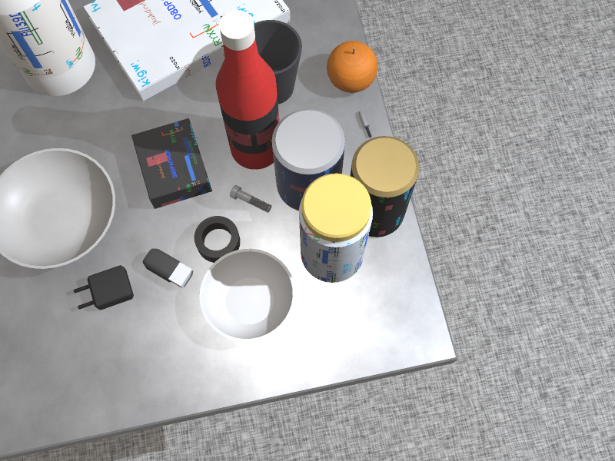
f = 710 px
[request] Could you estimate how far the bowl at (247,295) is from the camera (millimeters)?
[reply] 763
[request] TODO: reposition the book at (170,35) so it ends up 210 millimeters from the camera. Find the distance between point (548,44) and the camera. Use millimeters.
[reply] 1603
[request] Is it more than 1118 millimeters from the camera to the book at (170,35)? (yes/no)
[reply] no
